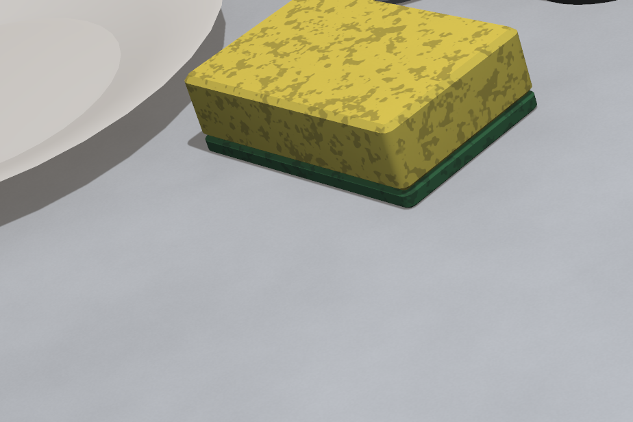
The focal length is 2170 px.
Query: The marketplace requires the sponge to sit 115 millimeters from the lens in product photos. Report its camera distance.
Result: Around 683 millimeters
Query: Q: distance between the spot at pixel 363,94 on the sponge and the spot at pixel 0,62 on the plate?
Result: Around 214 millimeters
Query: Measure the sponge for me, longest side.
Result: Around 109 millimeters
